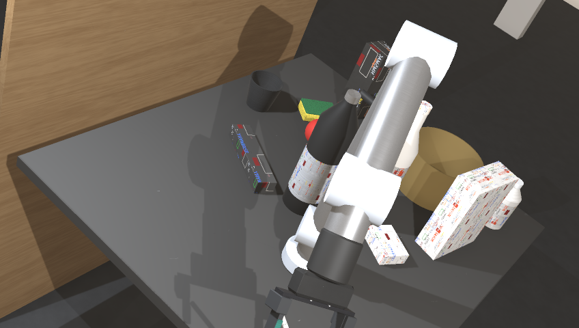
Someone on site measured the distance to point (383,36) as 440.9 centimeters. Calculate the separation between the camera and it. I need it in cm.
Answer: 440.9
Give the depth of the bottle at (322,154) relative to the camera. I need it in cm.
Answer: 161.6
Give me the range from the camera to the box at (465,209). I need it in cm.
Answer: 167.5
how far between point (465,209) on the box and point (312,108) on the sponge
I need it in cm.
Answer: 58.1
